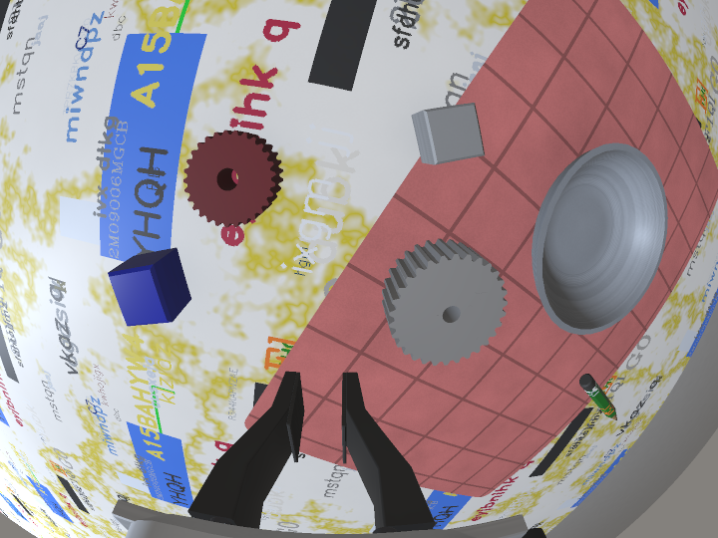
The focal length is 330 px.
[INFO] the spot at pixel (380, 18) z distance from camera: 10.8 centimetres
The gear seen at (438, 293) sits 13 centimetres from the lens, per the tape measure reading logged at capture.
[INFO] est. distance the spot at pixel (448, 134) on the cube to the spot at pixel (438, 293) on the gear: 6.2 centimetres
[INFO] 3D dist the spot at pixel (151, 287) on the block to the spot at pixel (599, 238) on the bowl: 21.9 centimetres
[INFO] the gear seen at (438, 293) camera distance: 13 centimetres
